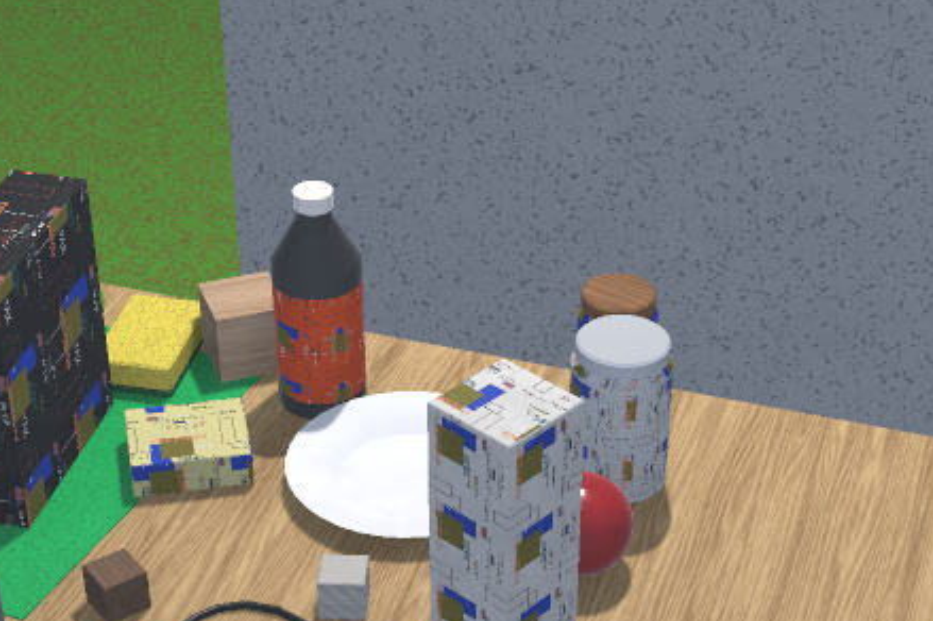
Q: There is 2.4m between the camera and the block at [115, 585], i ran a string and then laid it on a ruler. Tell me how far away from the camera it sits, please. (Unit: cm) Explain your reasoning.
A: Depth ≈ 240.0 cm (your figure)
Answer: 240.0 cm
